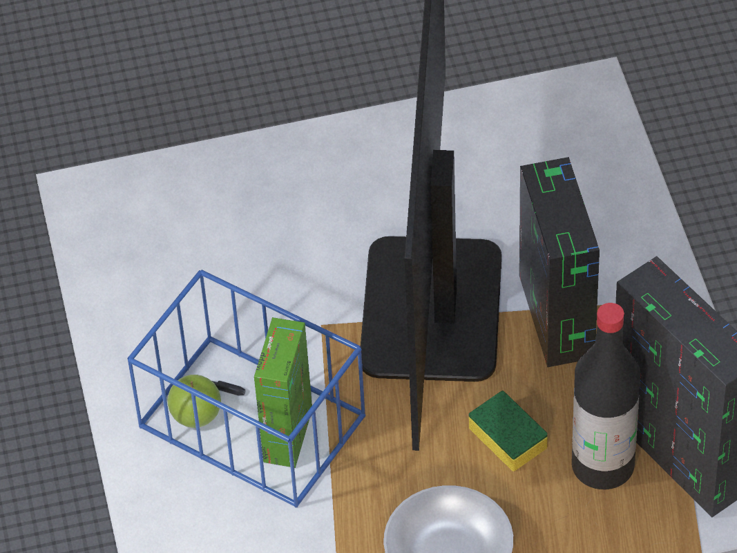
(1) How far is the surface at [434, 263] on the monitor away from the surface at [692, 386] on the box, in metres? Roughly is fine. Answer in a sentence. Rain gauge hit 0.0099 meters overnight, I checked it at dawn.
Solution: It's about 0.4 meters.
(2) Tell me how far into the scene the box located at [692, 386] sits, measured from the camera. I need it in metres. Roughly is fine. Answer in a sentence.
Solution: The box located at [692, 386] sits about 3.4 meters away.
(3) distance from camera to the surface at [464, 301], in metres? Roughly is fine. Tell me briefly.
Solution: 3.7 meters.
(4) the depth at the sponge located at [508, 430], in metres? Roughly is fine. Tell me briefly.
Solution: Maybe 3.6 meters.
